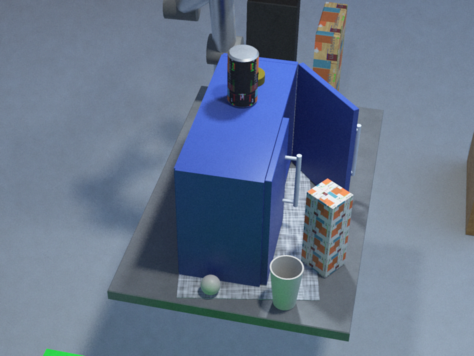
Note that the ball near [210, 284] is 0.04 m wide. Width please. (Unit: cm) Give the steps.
Actual size = 4.0 cm, as given
No estimate is needed, so the answer is 4.0 cm.
